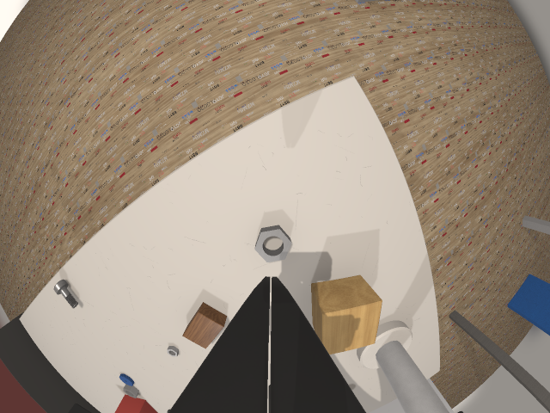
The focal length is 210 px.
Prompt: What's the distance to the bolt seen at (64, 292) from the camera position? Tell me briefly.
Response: Approximately 21 centimeters.

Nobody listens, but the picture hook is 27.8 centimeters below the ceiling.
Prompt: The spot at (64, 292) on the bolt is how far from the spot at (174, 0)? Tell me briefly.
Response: ~139.6 centimeters

